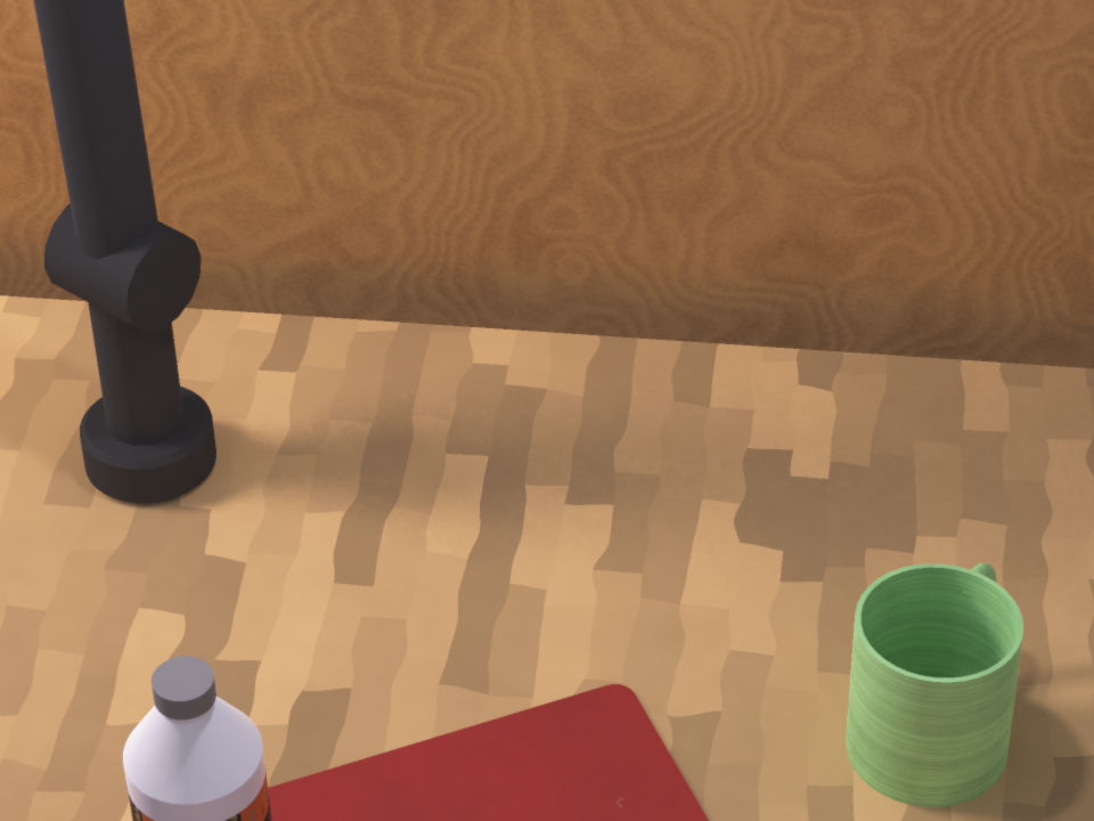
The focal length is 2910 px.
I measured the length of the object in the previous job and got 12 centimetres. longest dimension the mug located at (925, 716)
I'd say 13 centimetres.
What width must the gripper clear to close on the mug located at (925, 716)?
My estimate is 9 centimetres.
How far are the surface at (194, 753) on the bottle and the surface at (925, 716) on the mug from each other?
38 centimetres or so.
